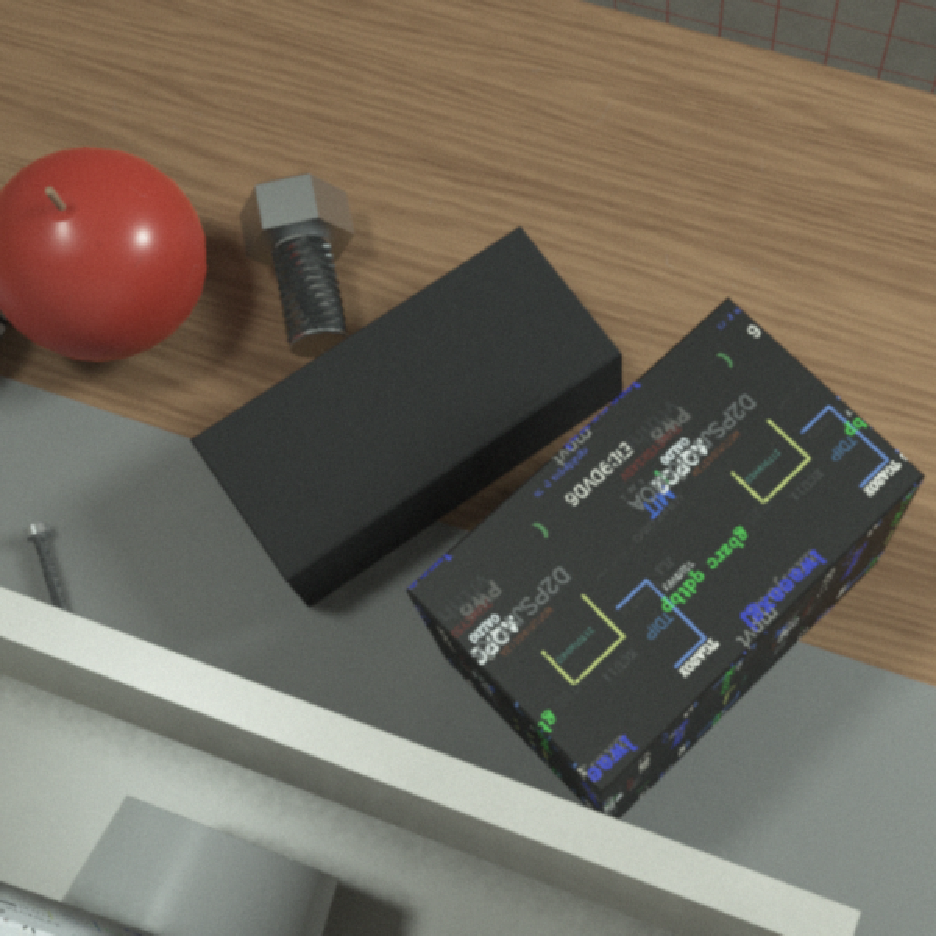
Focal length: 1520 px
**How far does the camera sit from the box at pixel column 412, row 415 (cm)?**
46

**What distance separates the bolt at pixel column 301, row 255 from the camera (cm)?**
49.3

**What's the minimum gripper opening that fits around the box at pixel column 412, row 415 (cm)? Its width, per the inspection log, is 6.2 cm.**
6.2

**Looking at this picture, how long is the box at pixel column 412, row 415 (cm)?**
12.2

